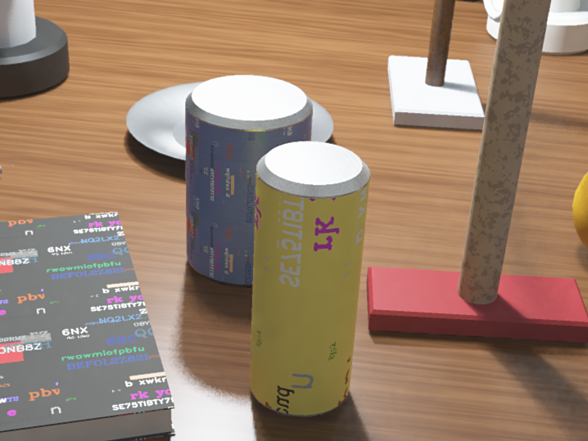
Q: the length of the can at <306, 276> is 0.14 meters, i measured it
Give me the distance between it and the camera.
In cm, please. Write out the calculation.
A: True size = 14.0 cm (from the question)
Opposite edges: (305, 417), (314, 141)
Apparent size = sqrt((314 - 305)^2 + (417 - 141)^2) = 276 px
Focal length ≈ 1060 px
Depth = focal length * true size / apparent size = 1060 * 14.0 / 276 = 53.8 cm
